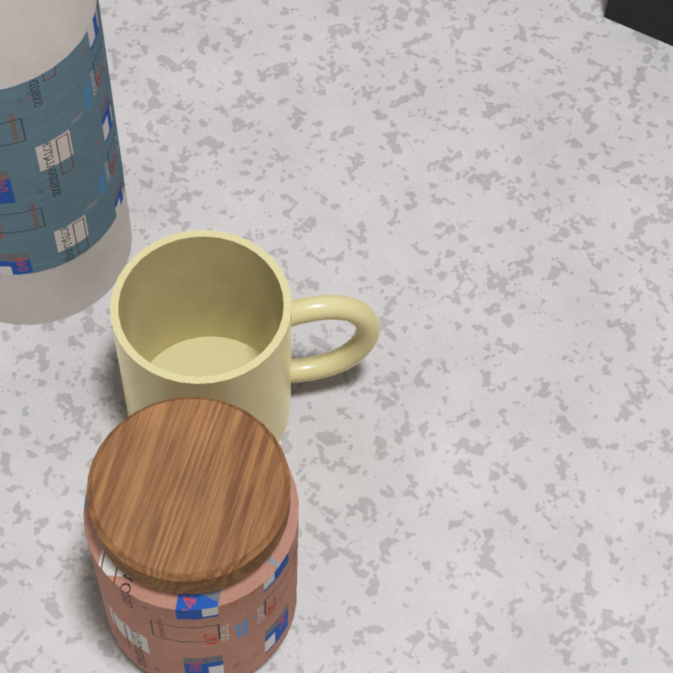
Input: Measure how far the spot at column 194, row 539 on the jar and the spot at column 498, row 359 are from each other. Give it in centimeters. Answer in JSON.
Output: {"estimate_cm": 20.8}
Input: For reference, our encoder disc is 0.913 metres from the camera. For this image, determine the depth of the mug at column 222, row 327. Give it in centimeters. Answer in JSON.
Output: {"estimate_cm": 66.1}
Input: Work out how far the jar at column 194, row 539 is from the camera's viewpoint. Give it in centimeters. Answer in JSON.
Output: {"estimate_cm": 50.9}
